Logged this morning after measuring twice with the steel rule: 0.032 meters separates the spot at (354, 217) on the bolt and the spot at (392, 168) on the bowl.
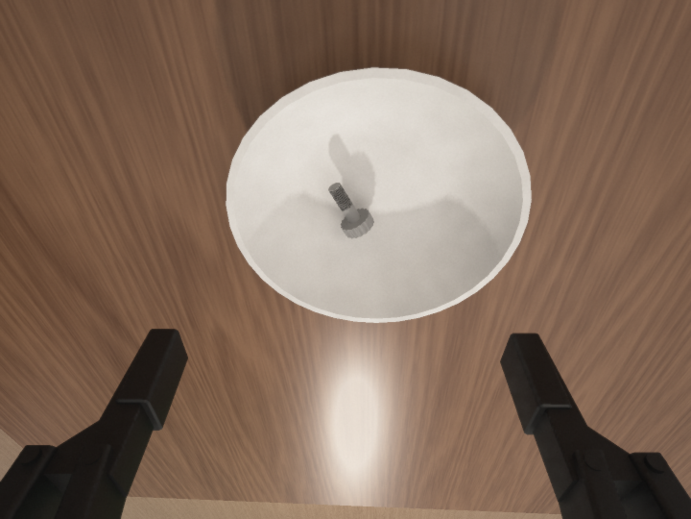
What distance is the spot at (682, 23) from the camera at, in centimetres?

approx. 17.3cm

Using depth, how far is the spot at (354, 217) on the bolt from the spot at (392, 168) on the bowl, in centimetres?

3.2cm

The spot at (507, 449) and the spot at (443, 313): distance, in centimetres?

approx. 21.5cm

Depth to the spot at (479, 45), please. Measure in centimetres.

approx. 18.2cm

